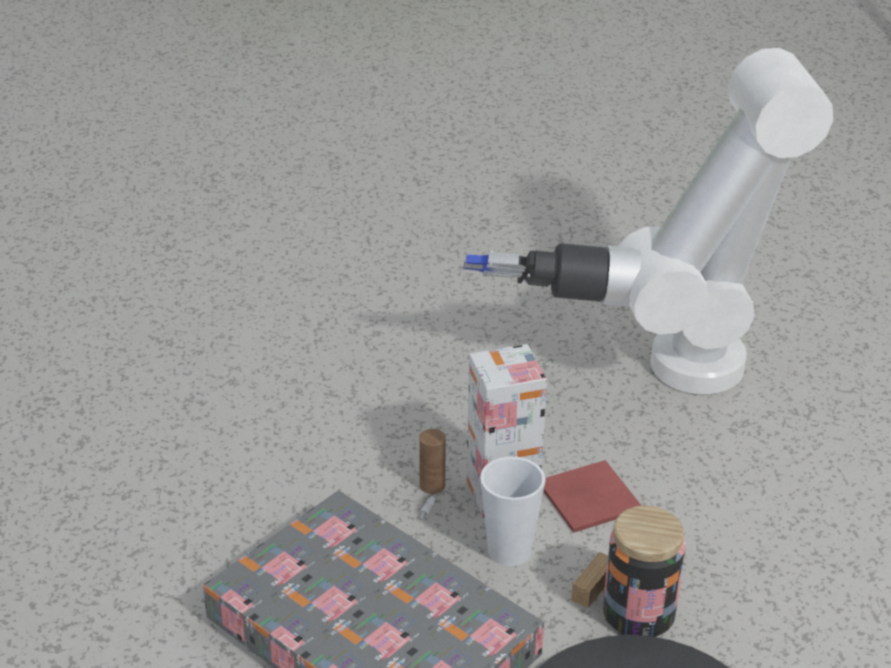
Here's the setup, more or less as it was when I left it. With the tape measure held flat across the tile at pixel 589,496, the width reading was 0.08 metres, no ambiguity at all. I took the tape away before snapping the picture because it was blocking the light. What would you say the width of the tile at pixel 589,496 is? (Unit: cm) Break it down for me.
True size = 8.0 cm (as stated)
Answer: 8.0 cm
